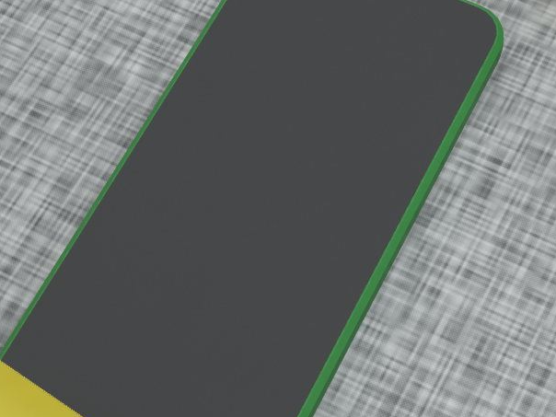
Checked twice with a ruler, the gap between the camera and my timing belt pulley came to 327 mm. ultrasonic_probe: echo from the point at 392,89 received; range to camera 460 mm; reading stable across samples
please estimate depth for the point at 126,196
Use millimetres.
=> 448 mm from the camera.
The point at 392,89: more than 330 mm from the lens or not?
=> yes
